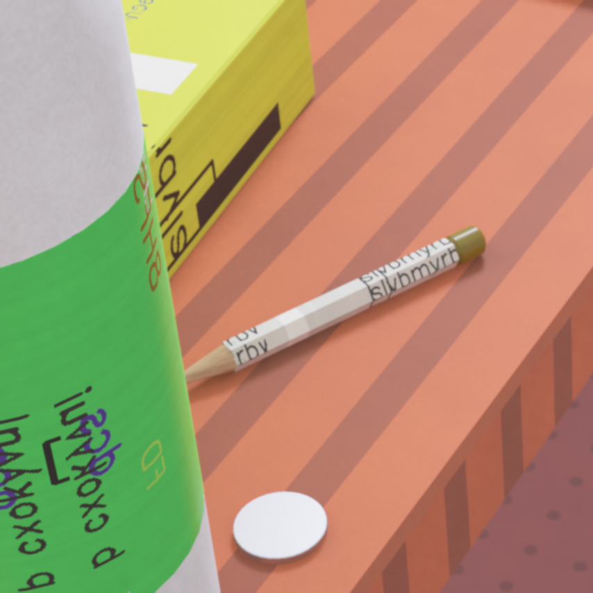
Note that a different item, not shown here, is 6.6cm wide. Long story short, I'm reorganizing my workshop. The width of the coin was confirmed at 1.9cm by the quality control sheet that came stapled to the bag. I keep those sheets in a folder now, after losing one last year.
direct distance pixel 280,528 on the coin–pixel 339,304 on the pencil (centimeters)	6.8
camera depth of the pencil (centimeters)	46.1
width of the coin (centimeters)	1.9
